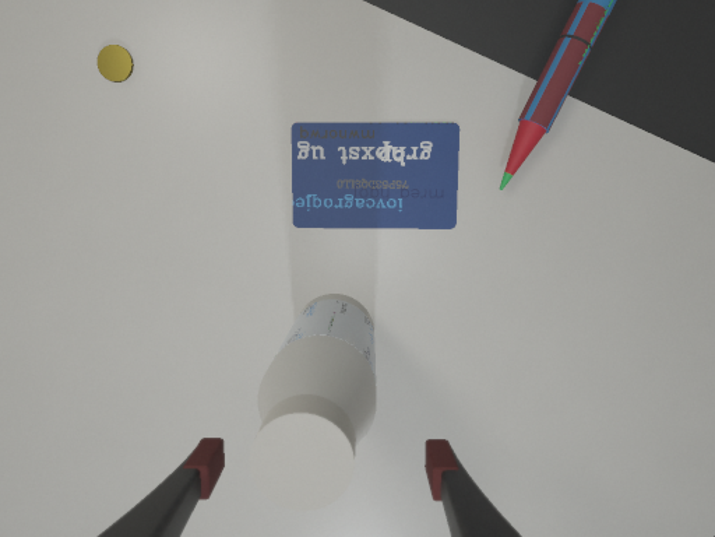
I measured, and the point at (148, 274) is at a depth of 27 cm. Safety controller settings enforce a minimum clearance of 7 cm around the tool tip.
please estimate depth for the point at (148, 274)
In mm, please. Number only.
270

